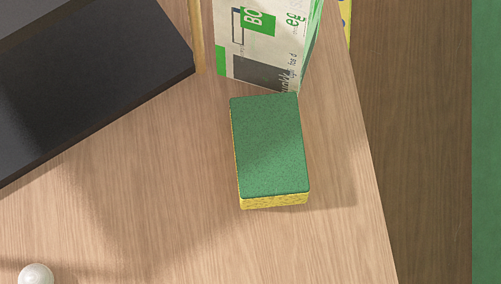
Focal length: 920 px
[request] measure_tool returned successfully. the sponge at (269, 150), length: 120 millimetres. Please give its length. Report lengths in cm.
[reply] 12 centimeters.
